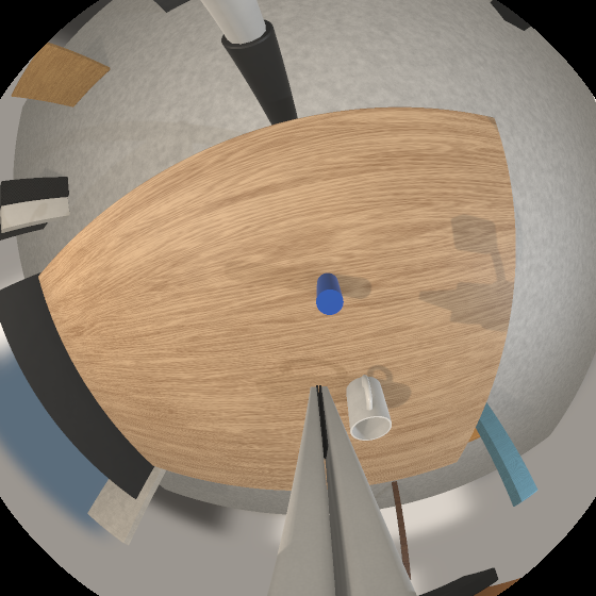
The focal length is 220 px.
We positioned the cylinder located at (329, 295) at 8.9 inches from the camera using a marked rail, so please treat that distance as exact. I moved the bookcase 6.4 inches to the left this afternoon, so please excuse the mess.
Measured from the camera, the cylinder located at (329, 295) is 8.9 inches away.
